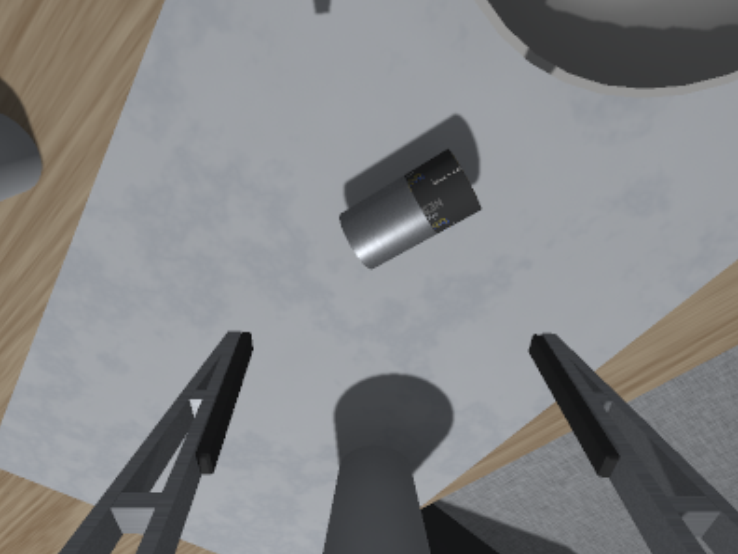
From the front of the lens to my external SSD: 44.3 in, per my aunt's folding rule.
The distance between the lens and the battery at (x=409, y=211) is 7.3 in.
